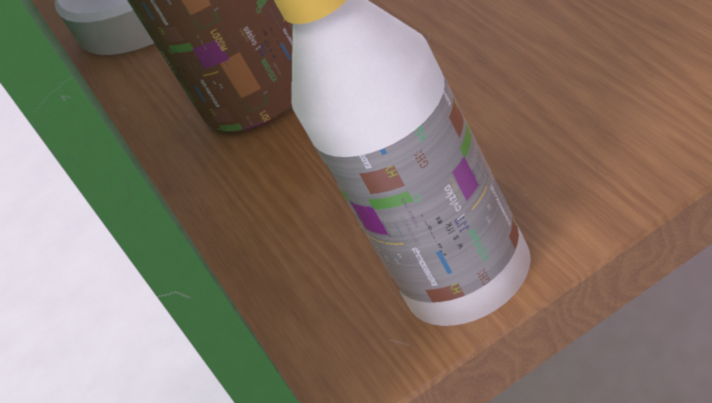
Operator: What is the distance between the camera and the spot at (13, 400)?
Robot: The camera is separated from the spot at (13, 400) by 175.3cm.
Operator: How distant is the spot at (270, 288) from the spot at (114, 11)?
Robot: Between the spot at (114, 11) and the spot at (270, 288), the distance is 29.2cm.
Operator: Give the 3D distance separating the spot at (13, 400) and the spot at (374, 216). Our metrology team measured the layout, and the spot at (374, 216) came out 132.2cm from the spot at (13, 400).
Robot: From the spot at (13, 400) to the spot at (374, 216) it is 132.2cm.
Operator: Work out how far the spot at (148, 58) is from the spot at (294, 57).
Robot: A straight line from the spot at (148, 58) to the spot at (294, 57) would be 39.3cm long.
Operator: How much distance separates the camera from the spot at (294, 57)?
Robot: The range from the camera to the spot at (294, 57) is 58.5cm.
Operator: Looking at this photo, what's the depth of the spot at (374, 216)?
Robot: Relative to the camera, the spot at (374, 216) sits at a depth of 61.2cm.
